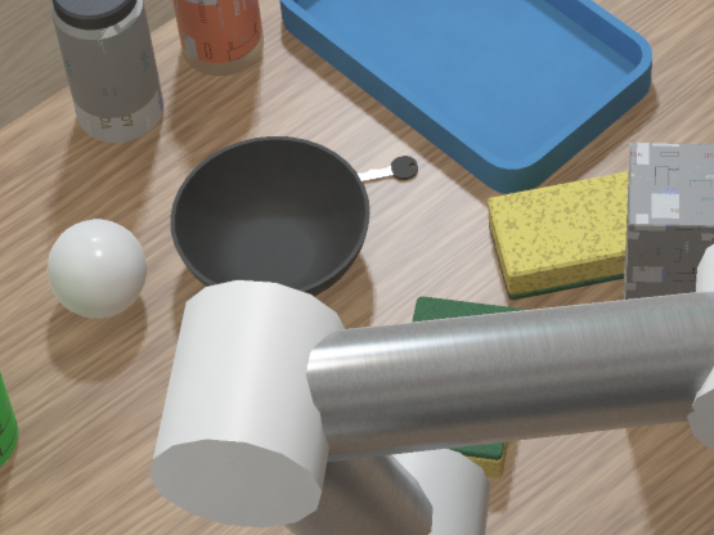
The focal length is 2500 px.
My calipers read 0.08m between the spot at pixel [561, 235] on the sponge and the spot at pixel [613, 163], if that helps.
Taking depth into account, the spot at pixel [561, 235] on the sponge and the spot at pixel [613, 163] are 0.08m apart.
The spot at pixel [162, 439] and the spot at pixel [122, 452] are 0.31m apart.
